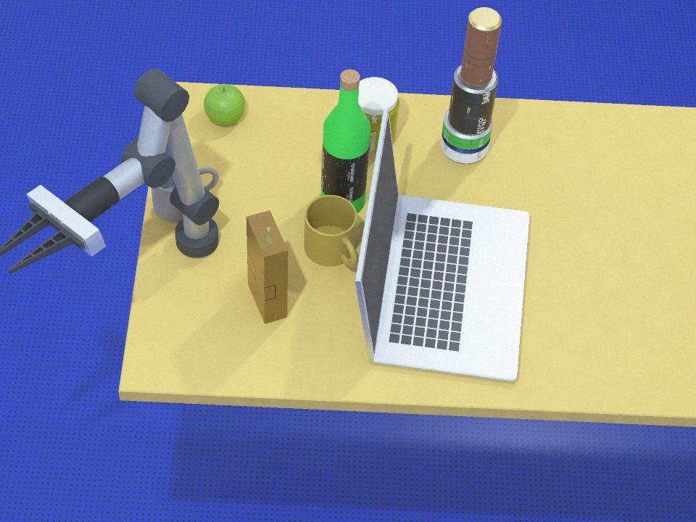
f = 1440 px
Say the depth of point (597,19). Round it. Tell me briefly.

Around 3.8 m.

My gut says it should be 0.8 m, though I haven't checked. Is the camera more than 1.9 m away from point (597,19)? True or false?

True.

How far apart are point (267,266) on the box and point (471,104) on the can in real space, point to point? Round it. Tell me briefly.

My estimate is 0.5 m.

